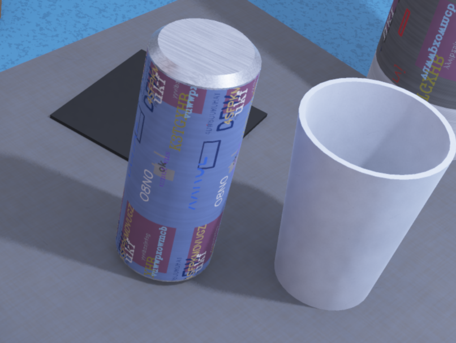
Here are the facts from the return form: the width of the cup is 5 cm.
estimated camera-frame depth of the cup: 36 cm
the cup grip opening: 5 cm
